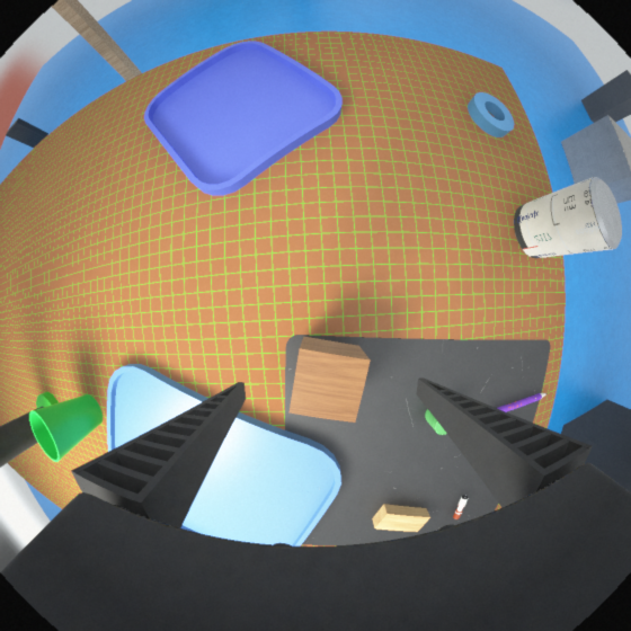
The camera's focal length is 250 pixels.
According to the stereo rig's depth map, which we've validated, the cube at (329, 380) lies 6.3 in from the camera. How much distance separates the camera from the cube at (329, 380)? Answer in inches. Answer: Using the given value, 6.3 in.
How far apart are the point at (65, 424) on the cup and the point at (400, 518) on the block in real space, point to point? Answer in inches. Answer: I get 14.7 in.
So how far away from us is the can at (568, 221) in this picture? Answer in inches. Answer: 4.6 in.
